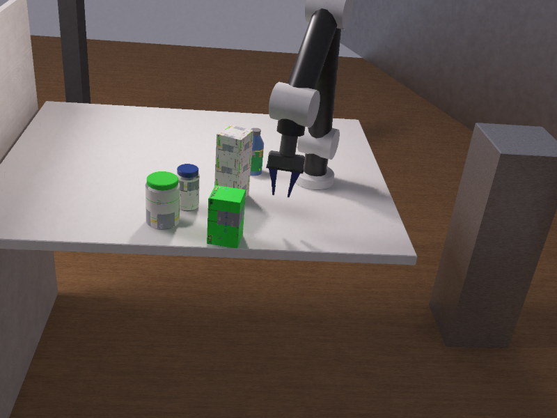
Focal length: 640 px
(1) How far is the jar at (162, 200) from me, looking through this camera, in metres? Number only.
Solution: 1.59
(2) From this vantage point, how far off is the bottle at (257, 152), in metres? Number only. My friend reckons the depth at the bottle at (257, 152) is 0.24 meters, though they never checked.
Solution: 1.91
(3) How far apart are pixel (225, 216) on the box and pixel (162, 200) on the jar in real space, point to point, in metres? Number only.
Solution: 0.17
